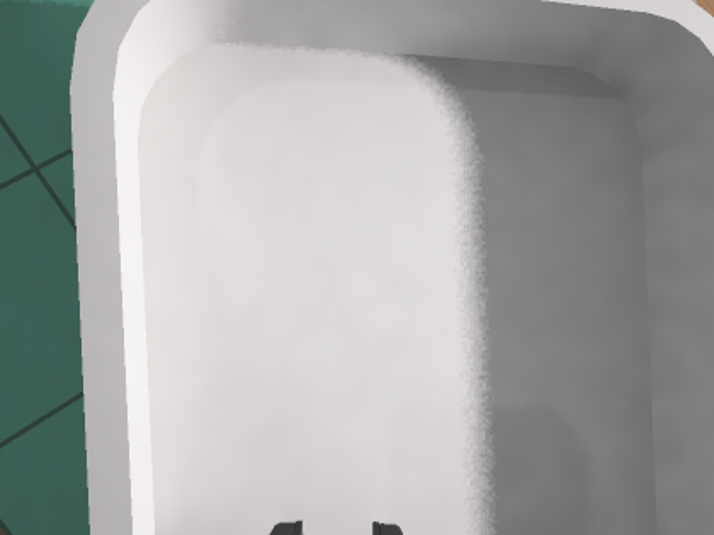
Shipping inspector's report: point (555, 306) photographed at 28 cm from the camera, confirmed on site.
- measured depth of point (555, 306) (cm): 28
